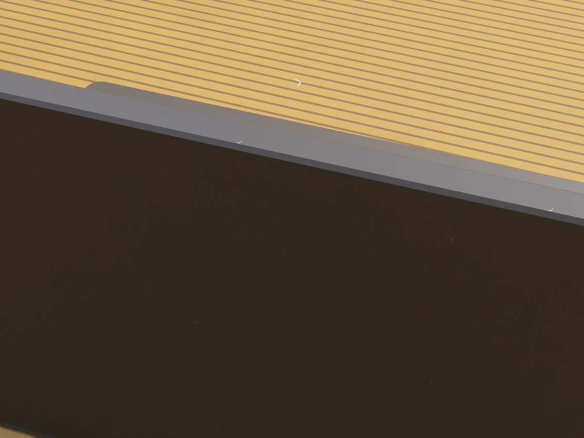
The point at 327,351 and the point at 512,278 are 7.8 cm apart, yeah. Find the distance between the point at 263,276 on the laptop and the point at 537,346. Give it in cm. 7.7 cm
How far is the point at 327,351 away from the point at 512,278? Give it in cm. 7.8 cm
